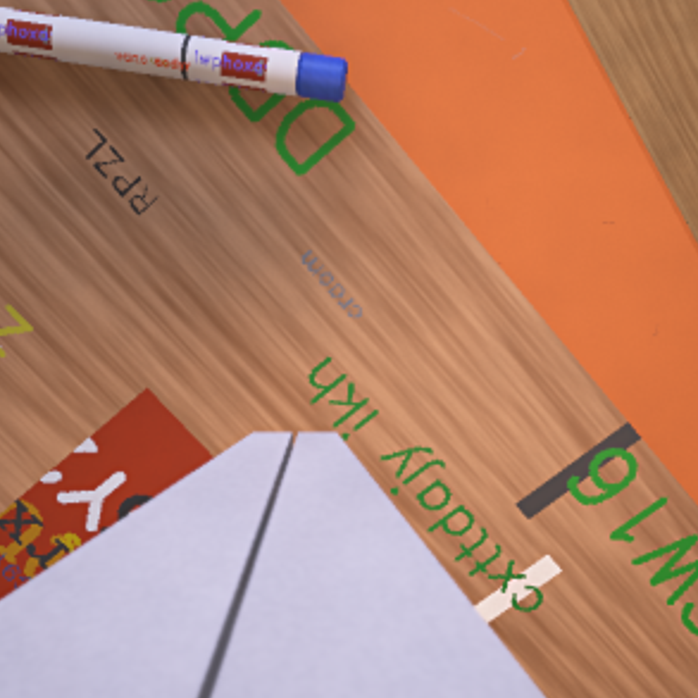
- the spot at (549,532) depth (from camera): 20.9 cm.
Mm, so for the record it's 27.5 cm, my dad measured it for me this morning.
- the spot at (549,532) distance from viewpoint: 27.5 cm.
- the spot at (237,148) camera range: 23.3 cm.
